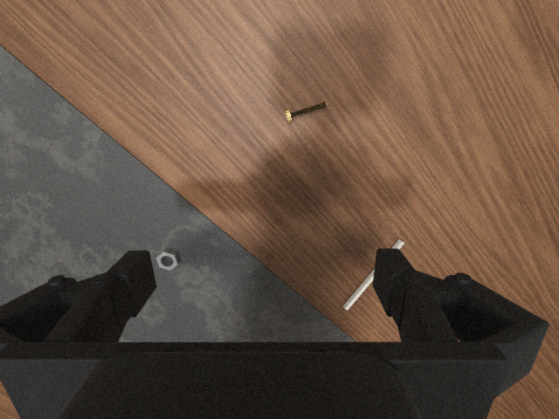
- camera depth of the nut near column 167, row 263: 24 centimeters
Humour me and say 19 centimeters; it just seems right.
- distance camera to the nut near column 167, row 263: 24 centimeters
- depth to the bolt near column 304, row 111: 19 centimeters
